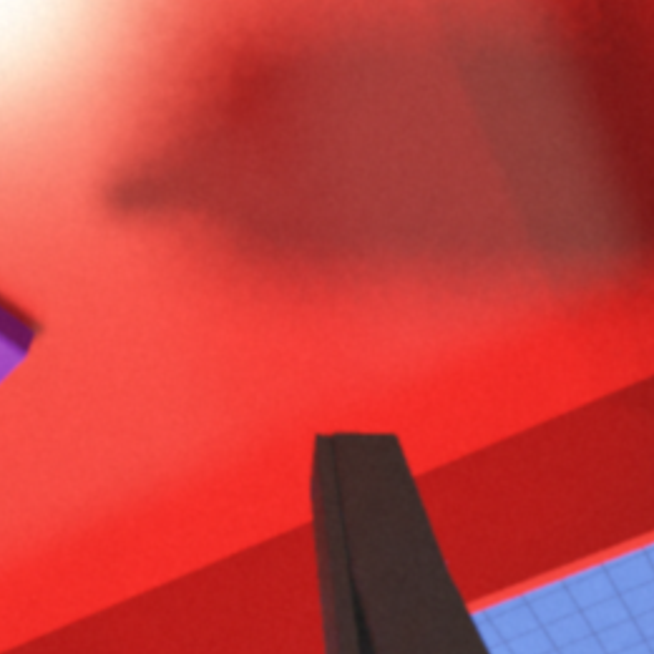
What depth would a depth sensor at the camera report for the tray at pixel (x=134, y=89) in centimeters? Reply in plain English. Its depth is about 15.5 cm.
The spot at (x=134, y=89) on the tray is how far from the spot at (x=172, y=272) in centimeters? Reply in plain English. It comes to 4.1 cm.
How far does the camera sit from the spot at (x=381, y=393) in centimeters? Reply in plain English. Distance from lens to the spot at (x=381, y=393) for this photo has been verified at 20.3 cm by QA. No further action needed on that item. 20.3 cm.
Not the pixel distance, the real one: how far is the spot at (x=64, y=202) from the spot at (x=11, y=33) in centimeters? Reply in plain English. It comes to 3.5 cm.
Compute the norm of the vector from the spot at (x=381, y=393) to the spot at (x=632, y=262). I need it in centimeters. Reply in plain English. I get 6.3 cm.
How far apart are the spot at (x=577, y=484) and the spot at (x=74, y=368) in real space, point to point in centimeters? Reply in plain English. It comes to 11.5 cm.
